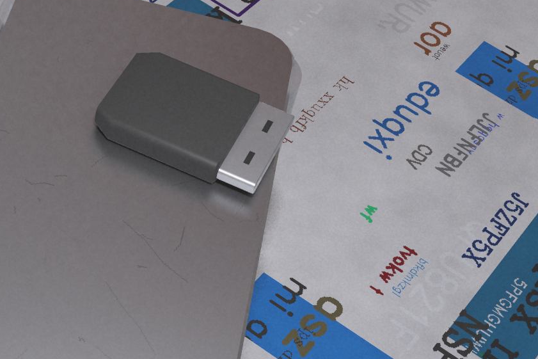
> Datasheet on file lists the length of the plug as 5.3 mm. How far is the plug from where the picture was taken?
~41 centimeters
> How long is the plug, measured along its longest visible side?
I think there's been a mix-up: it looks like 5.3 centimeters, not 5.3 mm.
